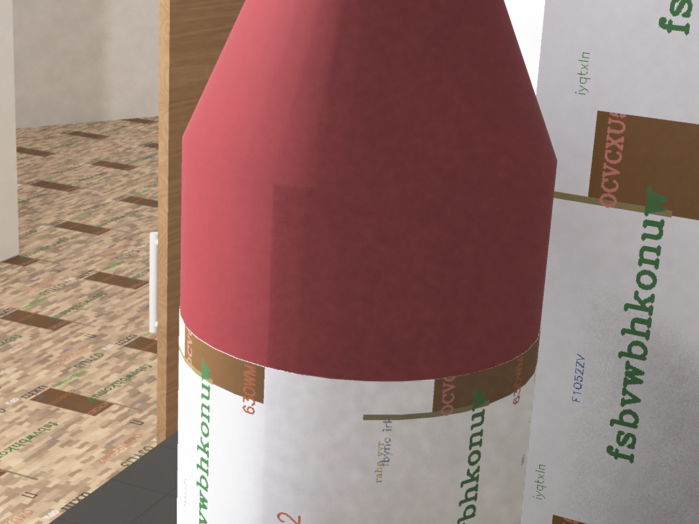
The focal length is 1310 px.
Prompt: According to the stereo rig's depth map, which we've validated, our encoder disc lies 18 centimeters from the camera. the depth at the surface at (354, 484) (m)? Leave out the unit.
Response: 0.248

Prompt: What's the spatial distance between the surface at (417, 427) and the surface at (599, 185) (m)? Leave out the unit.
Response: 0.082

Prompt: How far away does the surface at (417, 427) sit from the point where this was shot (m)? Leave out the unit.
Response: 0.246

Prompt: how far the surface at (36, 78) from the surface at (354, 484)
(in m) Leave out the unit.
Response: 3.782

